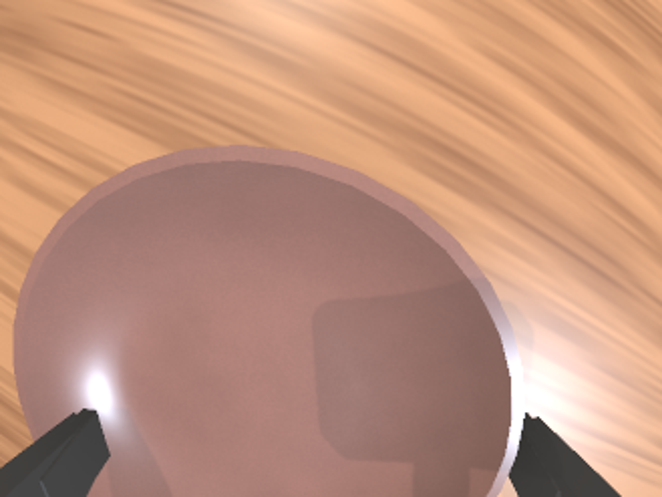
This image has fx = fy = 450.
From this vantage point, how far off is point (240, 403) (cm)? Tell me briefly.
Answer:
Roughly 11.8 cm.
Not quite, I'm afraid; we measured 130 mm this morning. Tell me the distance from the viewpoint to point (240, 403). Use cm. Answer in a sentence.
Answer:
It's 13 cm.
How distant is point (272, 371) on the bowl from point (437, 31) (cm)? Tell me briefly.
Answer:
10.8 cm
